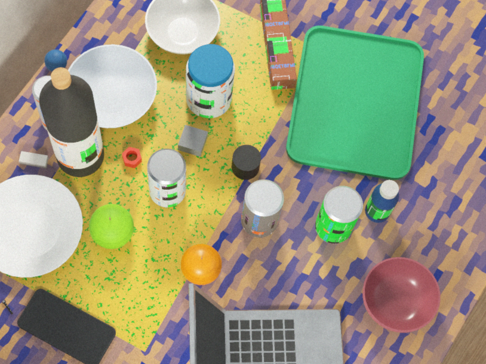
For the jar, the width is 0.3 feet.
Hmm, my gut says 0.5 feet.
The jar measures 0.3 feet across.
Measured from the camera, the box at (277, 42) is 6.1 feet away.
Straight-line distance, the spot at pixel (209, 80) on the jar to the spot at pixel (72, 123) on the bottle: 0.9 feet.
